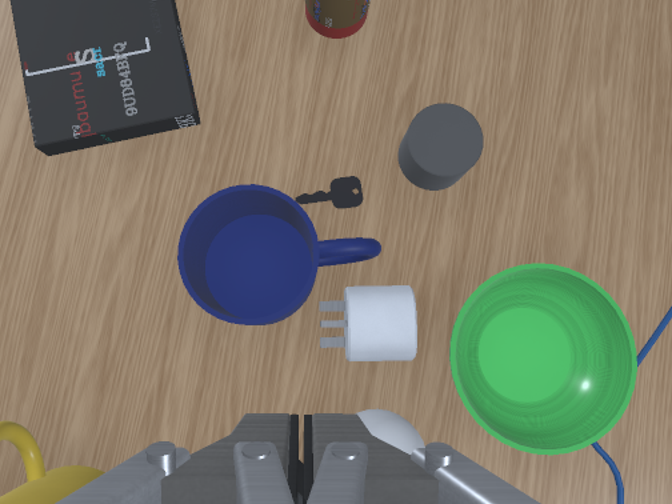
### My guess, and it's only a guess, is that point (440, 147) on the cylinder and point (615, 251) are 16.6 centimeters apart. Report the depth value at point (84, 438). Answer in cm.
38 centimeters

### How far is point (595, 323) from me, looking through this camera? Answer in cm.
38.7 centimeters

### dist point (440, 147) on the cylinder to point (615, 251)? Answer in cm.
13.9 centimeters

